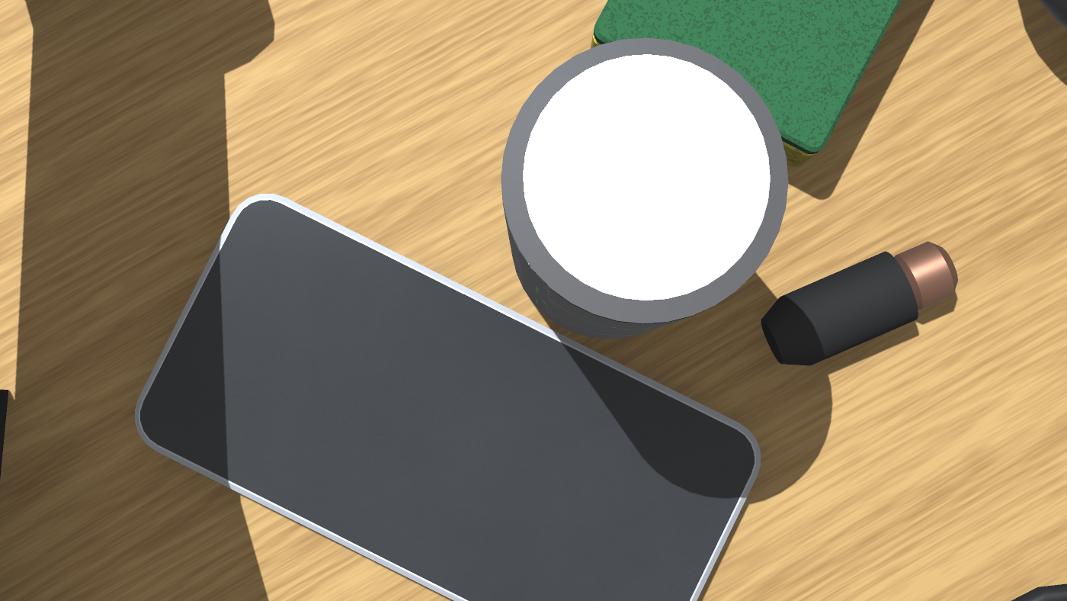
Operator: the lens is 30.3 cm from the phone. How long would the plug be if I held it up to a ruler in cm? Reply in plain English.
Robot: 4.2 cm end to end.
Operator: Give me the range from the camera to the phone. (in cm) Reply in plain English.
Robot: 30.3 cm.
